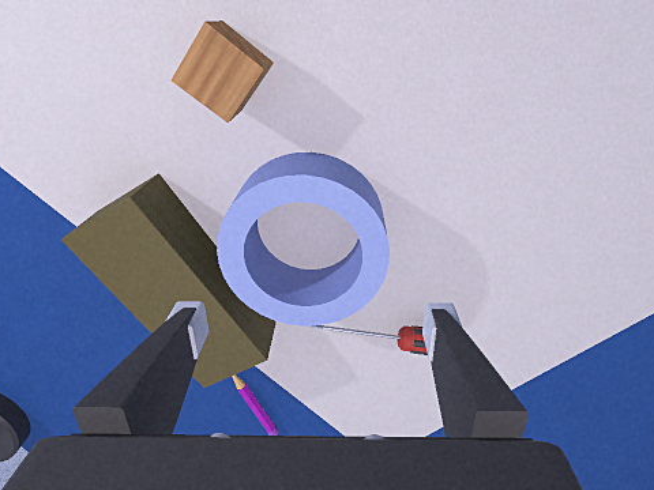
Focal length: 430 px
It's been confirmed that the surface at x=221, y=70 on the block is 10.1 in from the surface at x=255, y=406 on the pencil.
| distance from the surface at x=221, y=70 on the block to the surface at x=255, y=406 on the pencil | 10.1 in. |
